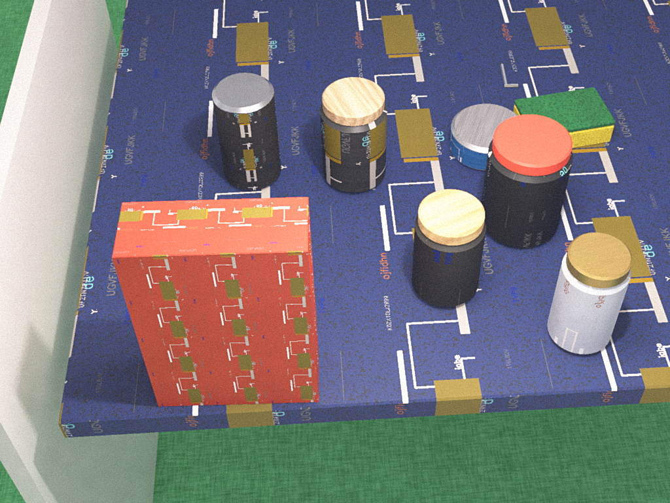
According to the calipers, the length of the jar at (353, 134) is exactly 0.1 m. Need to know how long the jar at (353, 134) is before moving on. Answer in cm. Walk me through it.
True span = 10.0 cm (from the question)
No estimate is needed, so the answer is 10.0 cm.
